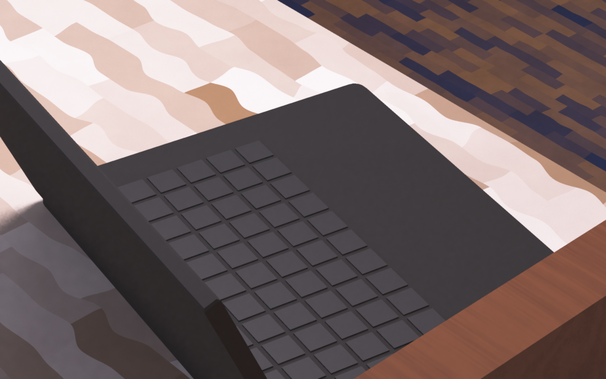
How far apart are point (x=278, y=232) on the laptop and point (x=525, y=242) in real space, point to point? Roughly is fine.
5 in.
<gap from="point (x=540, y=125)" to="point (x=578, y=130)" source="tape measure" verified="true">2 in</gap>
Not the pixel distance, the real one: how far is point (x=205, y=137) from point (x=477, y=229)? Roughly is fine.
6 in.
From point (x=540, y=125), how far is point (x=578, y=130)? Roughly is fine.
2 in.
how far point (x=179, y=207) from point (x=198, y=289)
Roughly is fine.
13 in.
